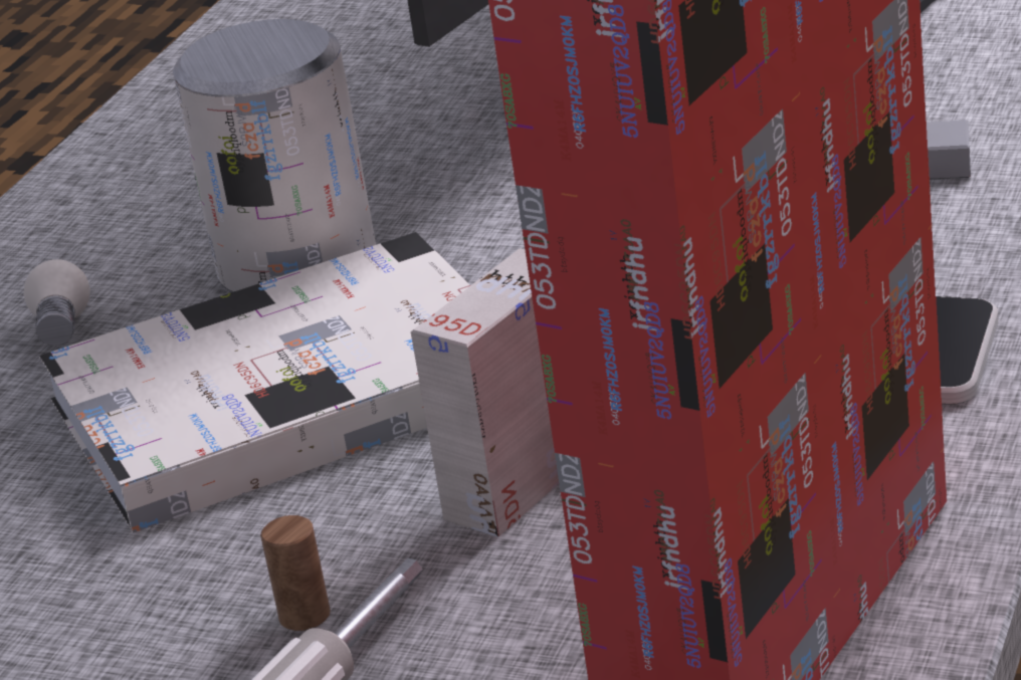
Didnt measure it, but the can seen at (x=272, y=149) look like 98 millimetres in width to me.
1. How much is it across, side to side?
73 millimetres
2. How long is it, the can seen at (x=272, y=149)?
114 millimetres
